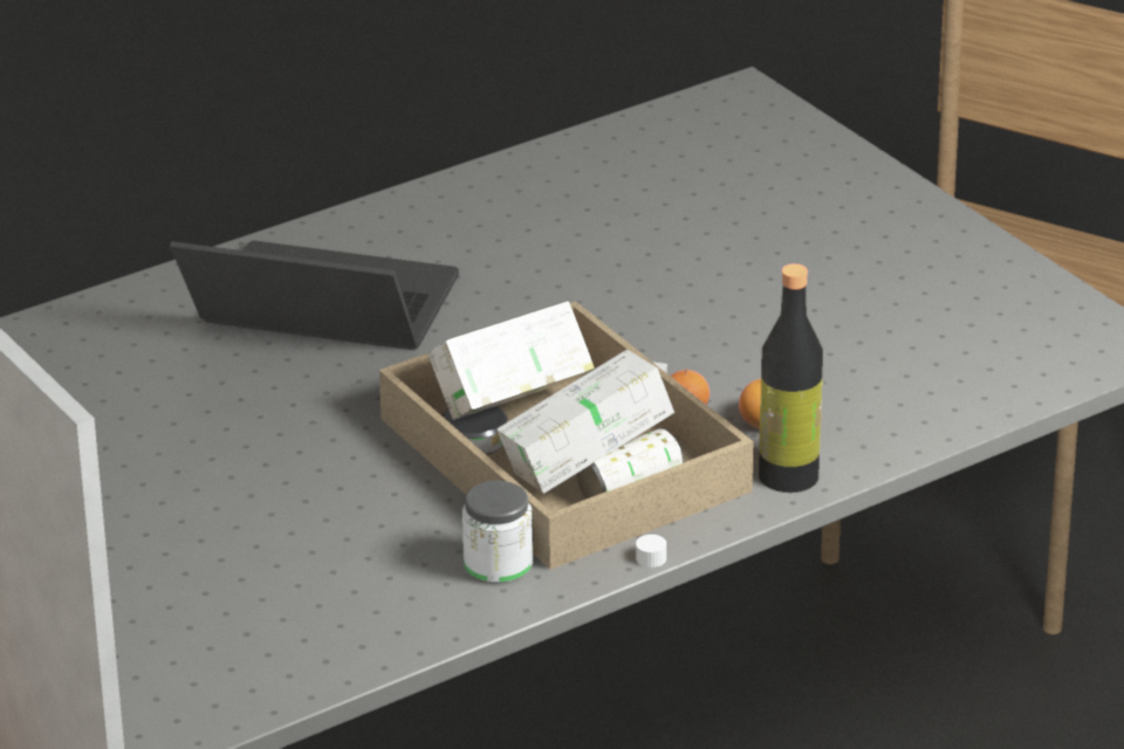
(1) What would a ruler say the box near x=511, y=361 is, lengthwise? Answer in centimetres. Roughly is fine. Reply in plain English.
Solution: The true length of the box near x=511, y=361, not its pixel size, is 19 centimeters.
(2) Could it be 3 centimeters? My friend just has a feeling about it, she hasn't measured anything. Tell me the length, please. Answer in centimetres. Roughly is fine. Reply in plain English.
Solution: The longest visible dimension of the box near x=511, y=361 is 19 centimeters.
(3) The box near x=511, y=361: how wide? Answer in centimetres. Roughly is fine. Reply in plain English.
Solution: Edge to edge, the box near x=511, y=361 spans 9 centimeters.
